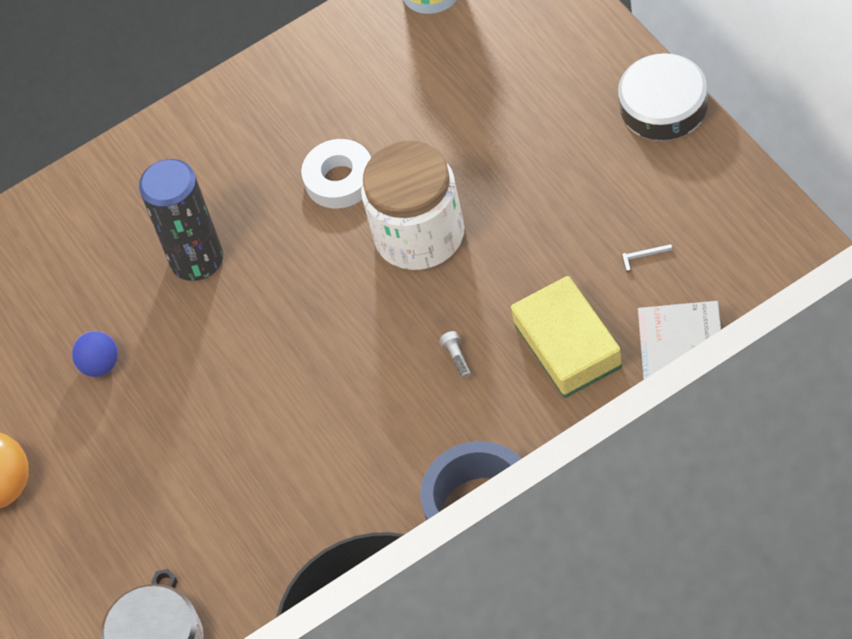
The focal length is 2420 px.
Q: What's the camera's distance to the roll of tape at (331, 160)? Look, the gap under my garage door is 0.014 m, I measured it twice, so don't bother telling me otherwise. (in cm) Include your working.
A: Real size ≈ 6.0 cm
Endpoints: (303, 167), (361, 178)
Size in pixels = sqrt((361 - 303)^2 + (178 - 167)^2) = 59 px
Depth = focal length * real size / size in pixels = 2420 * 6.0 / 59 = 246.1 cm
